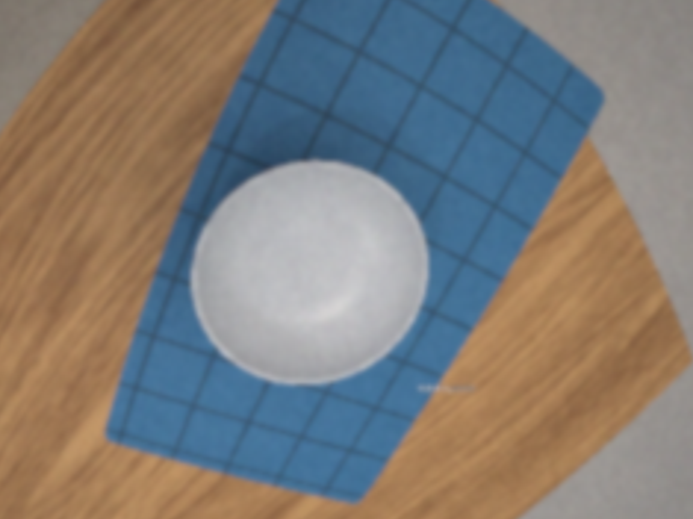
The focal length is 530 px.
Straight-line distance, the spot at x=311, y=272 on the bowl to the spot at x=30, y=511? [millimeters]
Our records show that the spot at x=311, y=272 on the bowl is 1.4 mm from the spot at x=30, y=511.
I think there's been a mix-up: it looks like 421 mm, not 1.4 mm.

